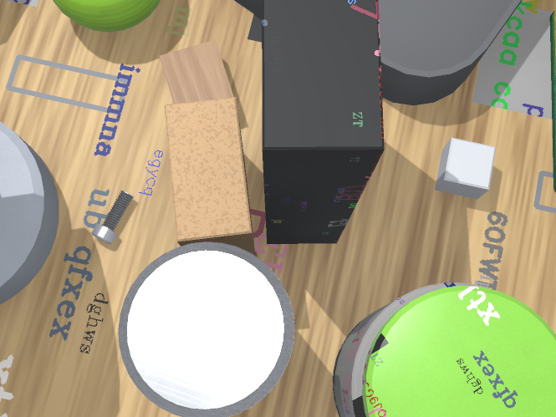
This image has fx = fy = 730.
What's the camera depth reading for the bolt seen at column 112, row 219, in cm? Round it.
39
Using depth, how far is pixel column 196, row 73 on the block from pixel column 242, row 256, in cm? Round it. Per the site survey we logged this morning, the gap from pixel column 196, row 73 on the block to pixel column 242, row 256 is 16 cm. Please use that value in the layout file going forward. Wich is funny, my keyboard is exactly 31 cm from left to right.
16
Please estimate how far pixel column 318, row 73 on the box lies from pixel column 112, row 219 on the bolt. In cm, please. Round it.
20
